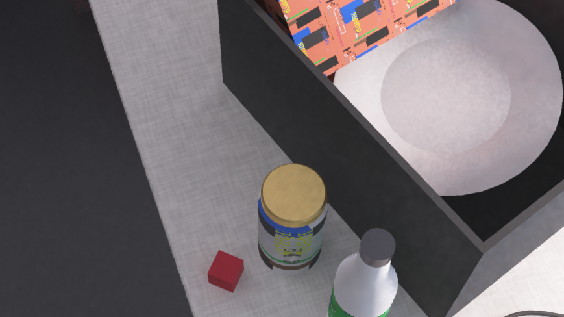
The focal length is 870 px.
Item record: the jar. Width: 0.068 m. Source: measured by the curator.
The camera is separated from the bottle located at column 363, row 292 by 0.797 m.
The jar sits 0.85 m from the camera.
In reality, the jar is 0.068 m wide.
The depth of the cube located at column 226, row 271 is 0.945 m.
